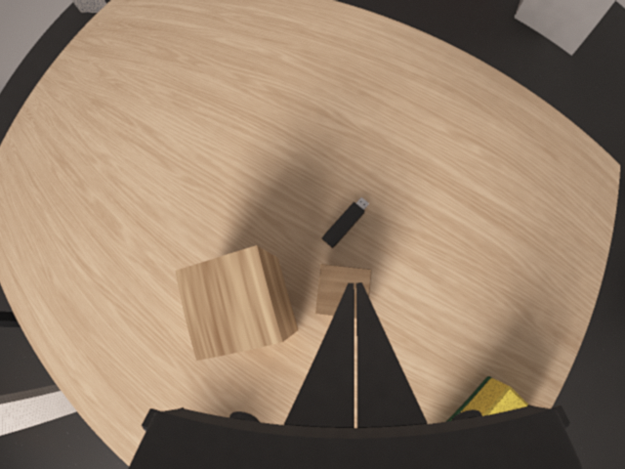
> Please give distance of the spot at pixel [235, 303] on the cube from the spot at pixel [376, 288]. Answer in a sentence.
Measured in 3D, the distance from the spot at pixel [235, 303] on the cube to the spot at pixel [376, 288] is 4.1 in.
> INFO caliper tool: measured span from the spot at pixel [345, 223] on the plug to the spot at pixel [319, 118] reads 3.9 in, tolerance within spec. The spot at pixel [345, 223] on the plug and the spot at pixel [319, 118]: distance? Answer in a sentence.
In the real scene, the spot at pixel [345, 223] on the plug and the spot at pixel [319, 118] are separated by 3.9 in, point to point.
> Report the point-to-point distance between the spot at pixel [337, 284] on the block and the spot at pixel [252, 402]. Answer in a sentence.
The direct distance between the spot at pixel [337, 284] on the block and the spot at pixel [252, 402] works out to 4.7 in.
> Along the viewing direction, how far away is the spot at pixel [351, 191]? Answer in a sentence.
The range from the camera to the spot at pixel [351, 191] is 9 in.
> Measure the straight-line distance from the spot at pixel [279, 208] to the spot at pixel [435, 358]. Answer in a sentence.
The vector from the spot at pixel [279, 208] to the spot at pixel [435, 358] has a length of 6.6 in.
